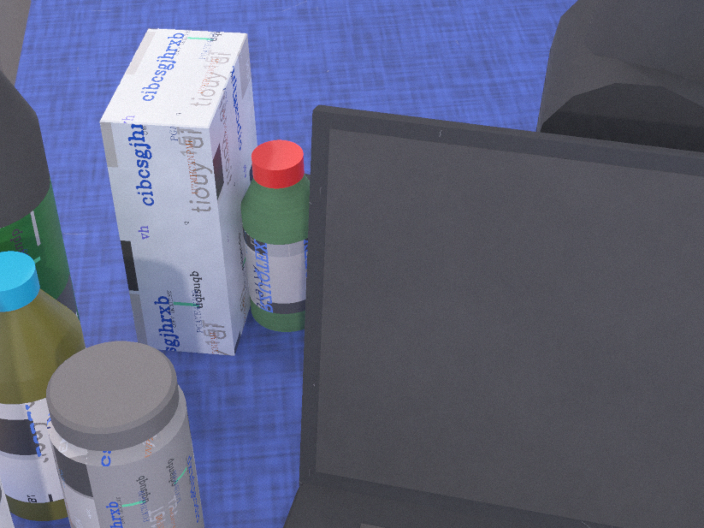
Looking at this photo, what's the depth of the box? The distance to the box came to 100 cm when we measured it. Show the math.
Distance from the camera = 100.0 cm (your figure)
There's nothing to calculate: the depth is 100.0 cm.
